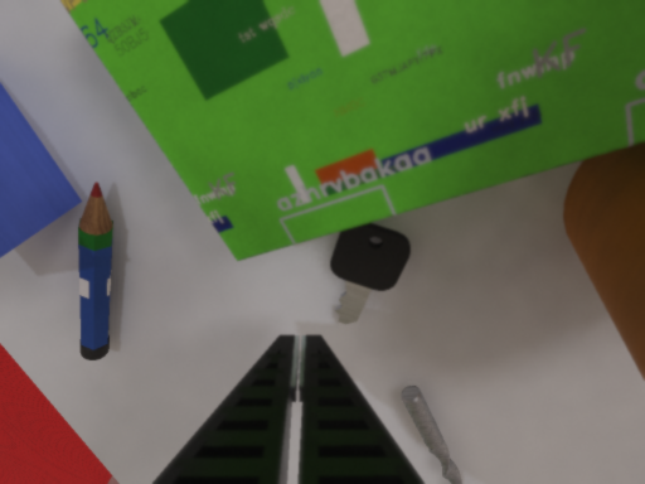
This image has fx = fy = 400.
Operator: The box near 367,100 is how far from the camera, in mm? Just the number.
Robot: 67
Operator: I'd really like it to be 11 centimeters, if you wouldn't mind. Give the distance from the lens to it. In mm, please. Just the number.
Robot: 67
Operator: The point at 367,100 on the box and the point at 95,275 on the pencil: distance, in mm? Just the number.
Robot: 112
